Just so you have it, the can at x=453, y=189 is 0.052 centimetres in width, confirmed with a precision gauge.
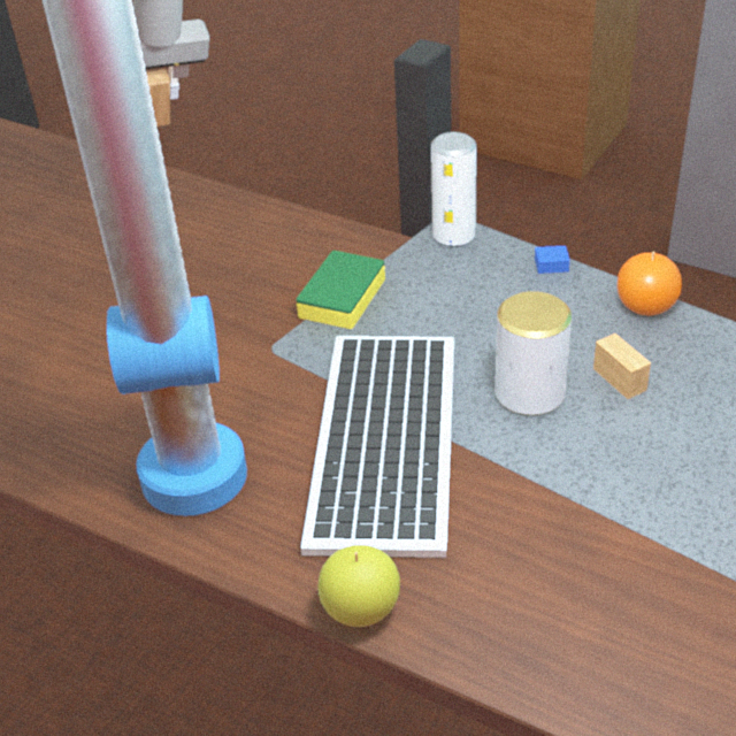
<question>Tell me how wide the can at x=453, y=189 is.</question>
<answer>0.052 centimetres can't be right. It looks like about 5.1 centimetres.</answer>
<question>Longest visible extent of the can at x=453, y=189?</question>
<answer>14 centimetres</answer>
